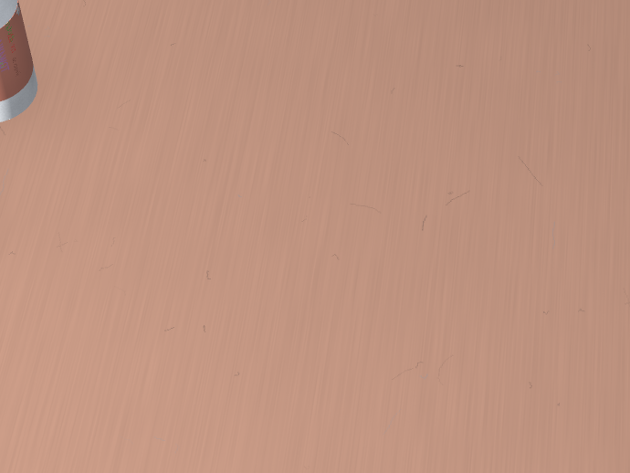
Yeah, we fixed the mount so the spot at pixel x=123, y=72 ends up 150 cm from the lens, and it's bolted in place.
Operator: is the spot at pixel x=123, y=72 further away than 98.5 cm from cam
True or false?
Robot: true
